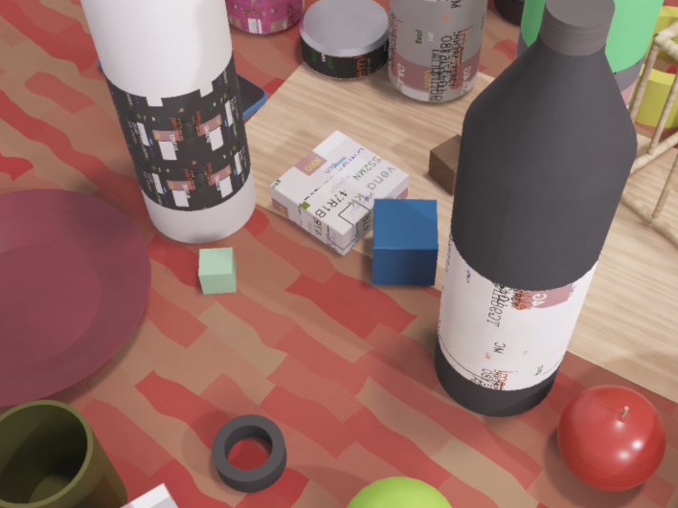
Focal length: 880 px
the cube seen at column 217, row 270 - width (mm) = 27
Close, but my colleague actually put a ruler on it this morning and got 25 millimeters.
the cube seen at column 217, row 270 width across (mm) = 25
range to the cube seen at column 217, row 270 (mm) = 607
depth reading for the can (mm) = 727
